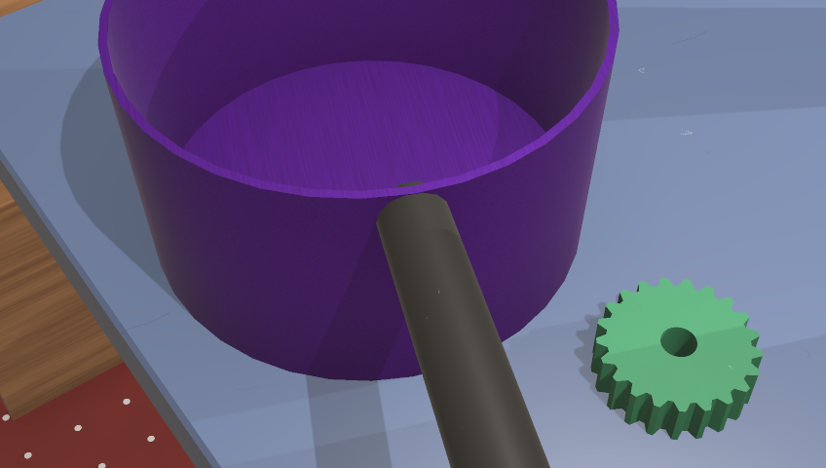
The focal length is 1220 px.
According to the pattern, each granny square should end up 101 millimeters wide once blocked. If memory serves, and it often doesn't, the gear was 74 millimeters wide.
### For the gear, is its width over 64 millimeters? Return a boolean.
false

